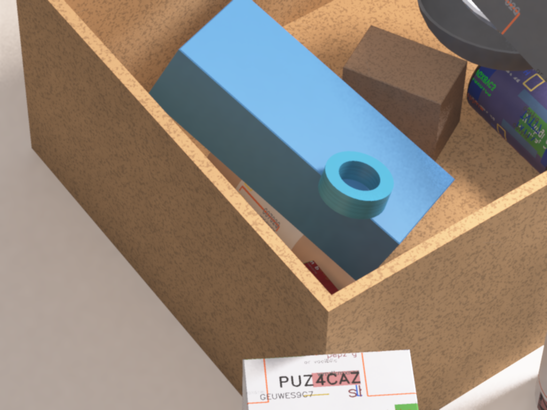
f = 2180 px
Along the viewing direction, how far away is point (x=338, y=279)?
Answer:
168 cm
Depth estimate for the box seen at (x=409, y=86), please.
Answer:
176 cm
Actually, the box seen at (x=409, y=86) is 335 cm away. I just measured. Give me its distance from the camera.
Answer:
335 cm
